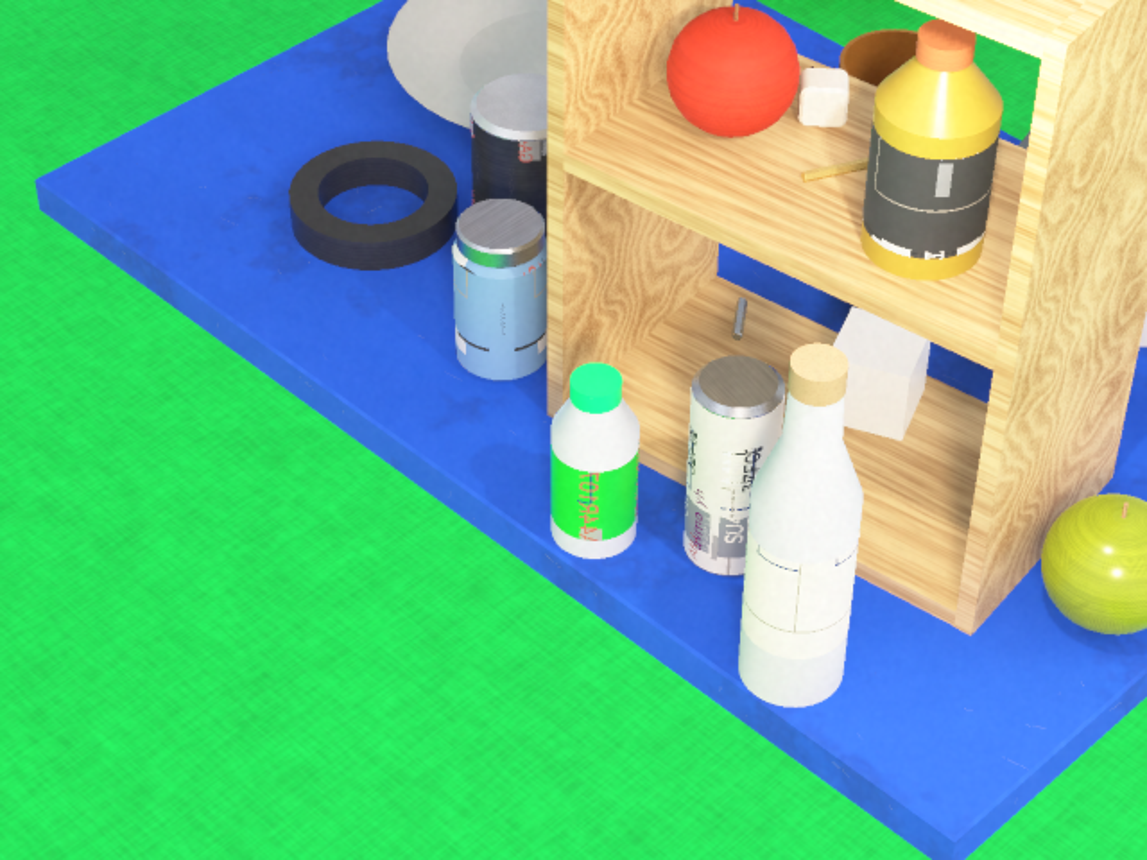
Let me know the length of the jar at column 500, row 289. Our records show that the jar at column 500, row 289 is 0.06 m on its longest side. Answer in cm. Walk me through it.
Actual size = 6.0 cm, as given
There's nothing to calculate: the length is 6.0 cm.
